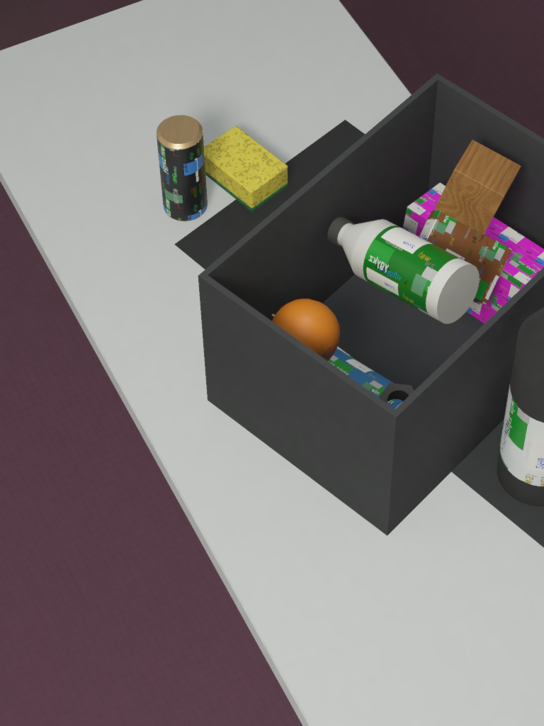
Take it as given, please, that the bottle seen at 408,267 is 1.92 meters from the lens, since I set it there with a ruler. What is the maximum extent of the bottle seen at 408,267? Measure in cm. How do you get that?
Distance = 192.0 cm, as given
Opposite edges: (331, 225), (472, 301)
Apparent size = √((472 - 331)² + (301 - 225)²) = 160 px
Focal length ≈ 1810 px
Physical size = distance × apparent size / focal length = 192.0 × 160 / 1810 = 17.0 cm
